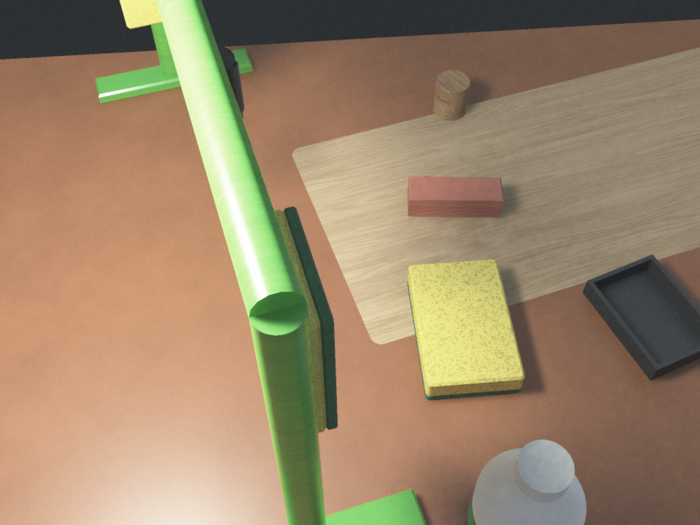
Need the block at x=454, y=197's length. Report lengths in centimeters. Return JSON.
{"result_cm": 8.5}
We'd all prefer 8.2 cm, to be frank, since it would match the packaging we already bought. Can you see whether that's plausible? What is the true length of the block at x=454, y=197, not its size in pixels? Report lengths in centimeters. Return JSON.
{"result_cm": 8.5}
